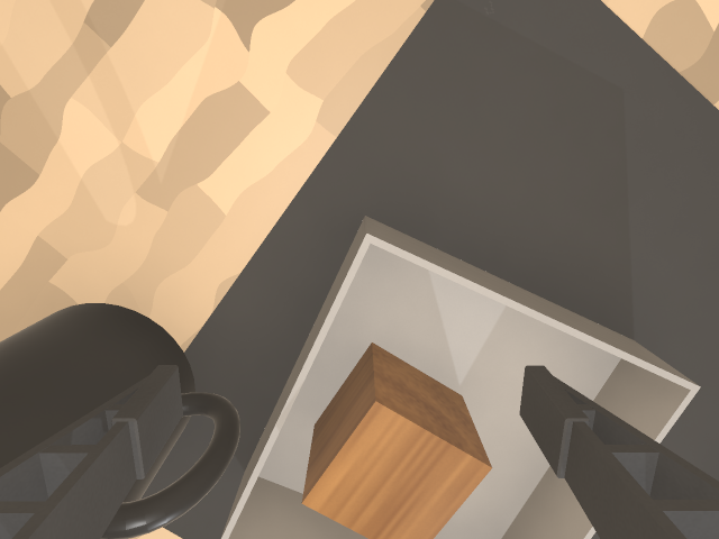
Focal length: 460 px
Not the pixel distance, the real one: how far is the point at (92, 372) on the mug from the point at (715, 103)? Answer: 27.5 cm.
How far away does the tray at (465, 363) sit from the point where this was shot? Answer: 22.3 cm.
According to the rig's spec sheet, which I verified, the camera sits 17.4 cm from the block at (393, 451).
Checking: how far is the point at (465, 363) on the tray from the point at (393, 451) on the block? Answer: 6.7 cm.
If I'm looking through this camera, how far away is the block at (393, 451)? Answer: 17.4 cm.
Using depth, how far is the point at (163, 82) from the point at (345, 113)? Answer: 7.8 cm.
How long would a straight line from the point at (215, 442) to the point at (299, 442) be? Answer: 7.7 cm.
